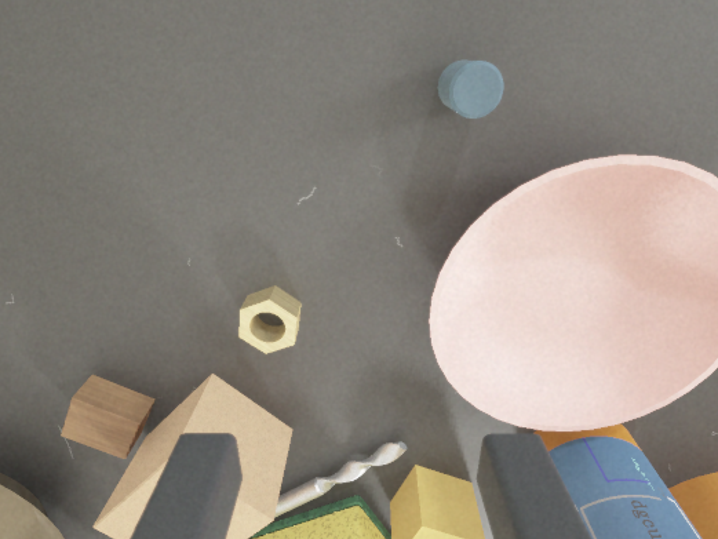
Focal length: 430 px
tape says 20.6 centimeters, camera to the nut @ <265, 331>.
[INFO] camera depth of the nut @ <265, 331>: 20.6 centimeters
